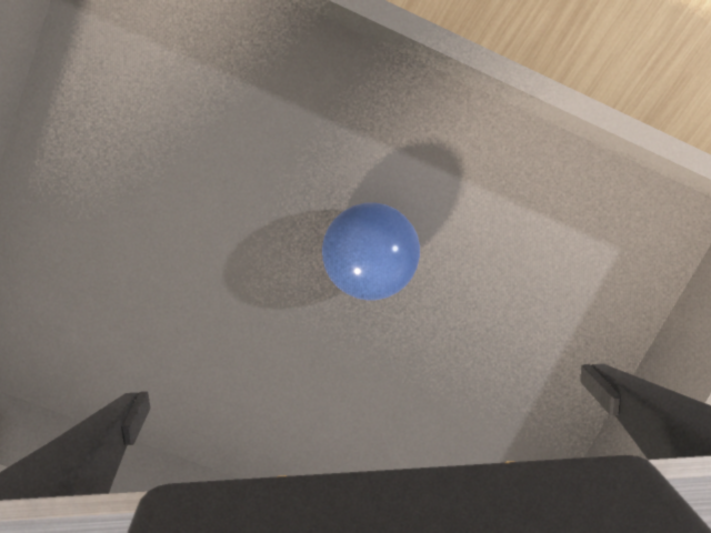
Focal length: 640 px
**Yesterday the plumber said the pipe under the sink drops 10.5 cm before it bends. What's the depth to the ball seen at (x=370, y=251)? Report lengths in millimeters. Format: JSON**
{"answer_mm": 243}

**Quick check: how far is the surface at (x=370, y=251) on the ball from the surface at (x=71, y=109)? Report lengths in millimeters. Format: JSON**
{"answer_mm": 137}

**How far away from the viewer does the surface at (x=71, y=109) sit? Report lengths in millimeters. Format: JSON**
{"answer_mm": 259}

